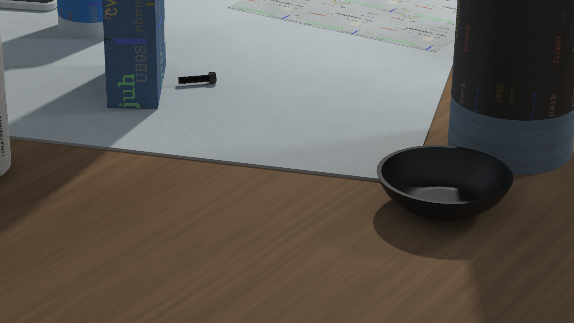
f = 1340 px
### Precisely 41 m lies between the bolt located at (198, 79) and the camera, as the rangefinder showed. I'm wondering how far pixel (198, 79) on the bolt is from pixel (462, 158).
9.8 inches

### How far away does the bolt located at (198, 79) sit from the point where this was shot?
41 m can't be right. It looks like about 41.2 inches.

